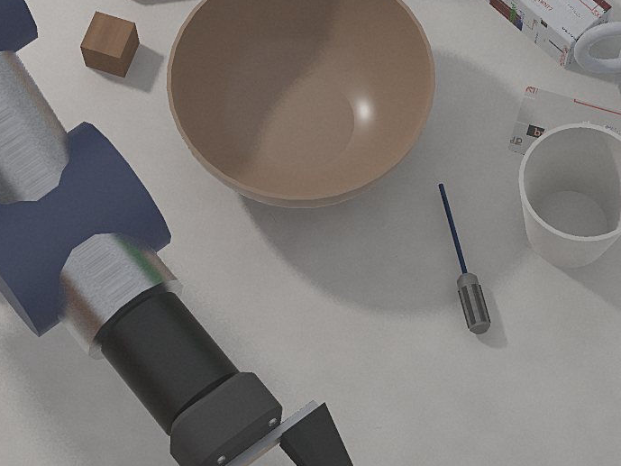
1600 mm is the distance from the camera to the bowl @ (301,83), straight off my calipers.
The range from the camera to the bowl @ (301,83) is 1600 mm.
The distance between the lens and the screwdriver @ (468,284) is 1508 mm.
